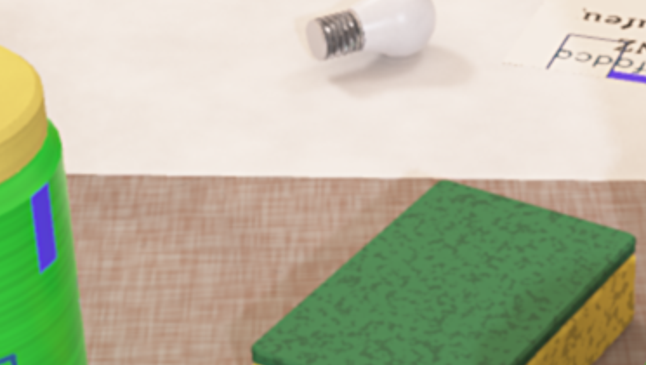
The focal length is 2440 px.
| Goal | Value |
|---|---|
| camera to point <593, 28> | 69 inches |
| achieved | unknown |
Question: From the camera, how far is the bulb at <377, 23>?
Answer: 36.2 inches.

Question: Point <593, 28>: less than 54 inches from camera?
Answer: Yes.

